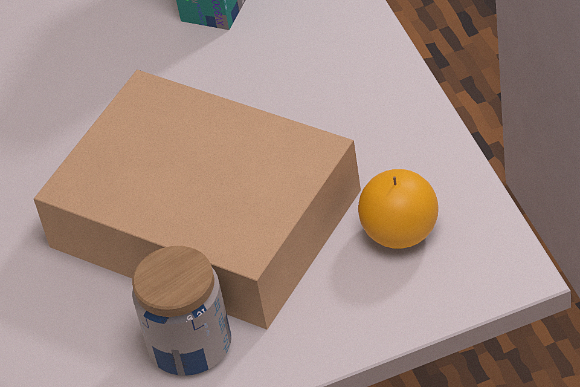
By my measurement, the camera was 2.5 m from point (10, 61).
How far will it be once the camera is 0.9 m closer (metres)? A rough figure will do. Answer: 1.6 m
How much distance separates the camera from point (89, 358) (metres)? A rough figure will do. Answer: 2.2 m
